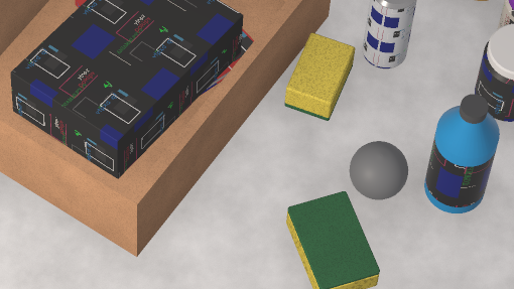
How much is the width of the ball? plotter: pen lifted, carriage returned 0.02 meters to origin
~0.06 meters

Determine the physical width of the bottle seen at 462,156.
~0.07 meters

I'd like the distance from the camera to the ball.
~2.5 meters

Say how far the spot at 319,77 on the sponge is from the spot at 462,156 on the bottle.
~0.23 meters

